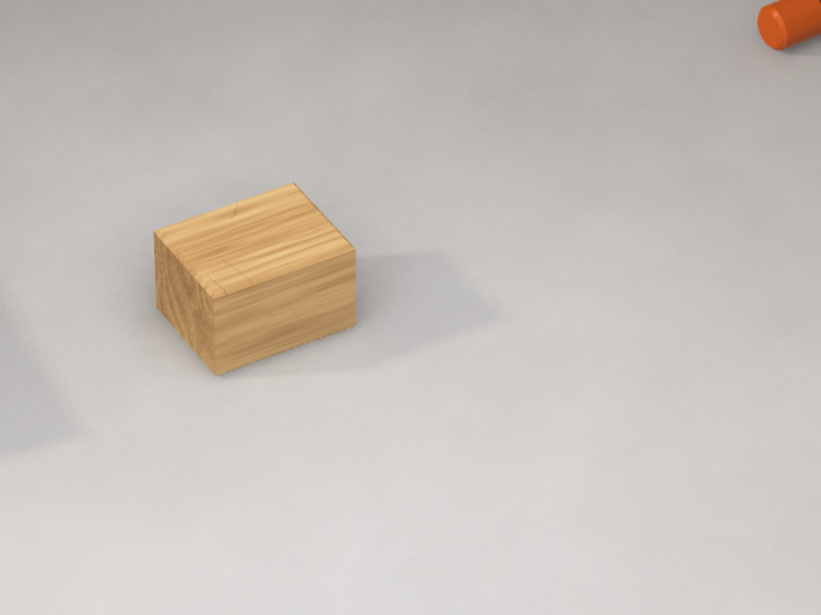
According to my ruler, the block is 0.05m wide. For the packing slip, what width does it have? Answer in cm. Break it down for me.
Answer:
Physical size ≈ 5.0 cm (your figure)
Answer: 5.0 cm
